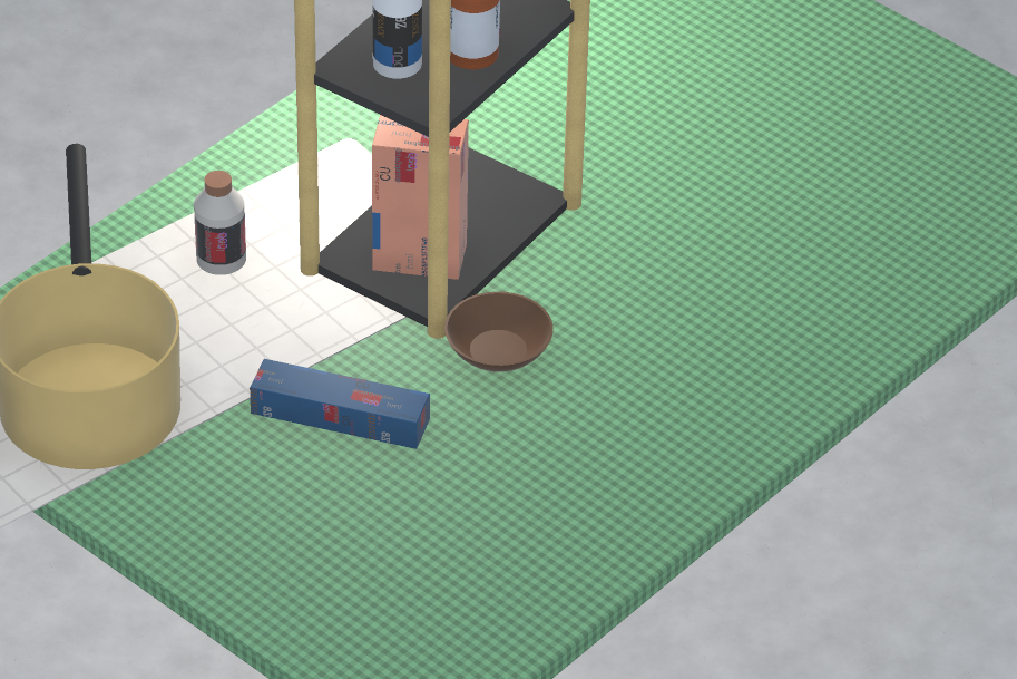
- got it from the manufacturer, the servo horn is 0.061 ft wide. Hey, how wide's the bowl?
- 0.4 ft
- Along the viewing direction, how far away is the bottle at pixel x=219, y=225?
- 14 ft
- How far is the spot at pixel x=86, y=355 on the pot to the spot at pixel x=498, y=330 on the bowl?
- 1.5 ft
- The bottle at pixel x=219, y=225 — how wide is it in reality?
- 0.2 ft
